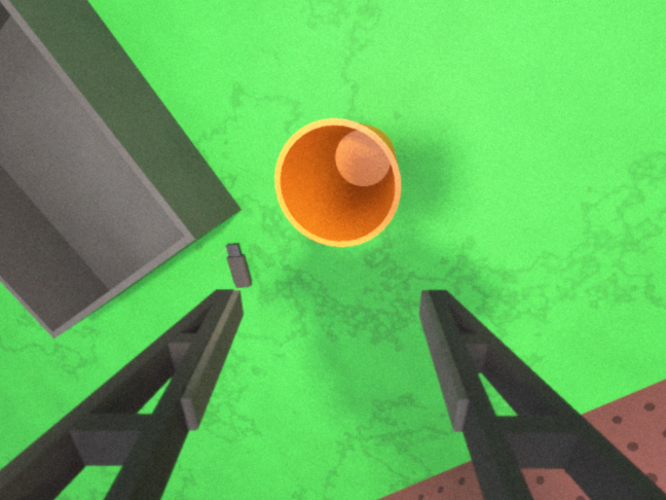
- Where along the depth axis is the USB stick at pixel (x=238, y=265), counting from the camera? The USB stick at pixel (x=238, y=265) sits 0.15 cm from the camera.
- About 34.7 cm, going by the photo. Is 0.15 cm a typo?
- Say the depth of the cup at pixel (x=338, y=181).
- I'd say 28.6 cm.
